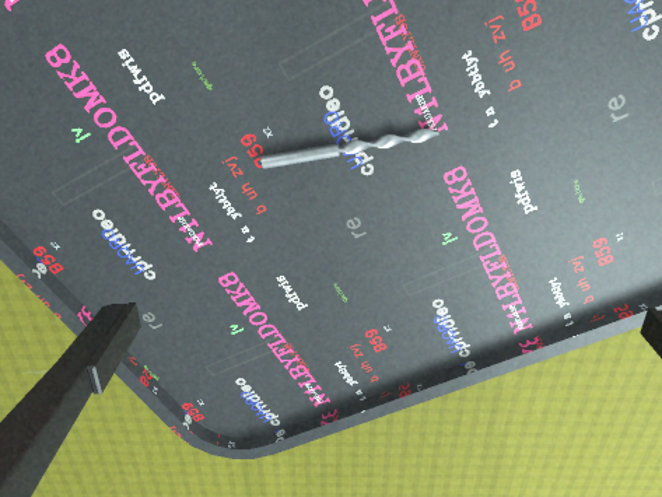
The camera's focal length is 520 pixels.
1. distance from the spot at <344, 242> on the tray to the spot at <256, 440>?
About 11.9 centimeters.
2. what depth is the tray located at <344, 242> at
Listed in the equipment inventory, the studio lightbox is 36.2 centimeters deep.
About 20.1 centimeters.
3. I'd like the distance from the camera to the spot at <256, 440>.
About 25.7 centimeters.
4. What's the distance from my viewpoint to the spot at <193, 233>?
About 20 centimeters.
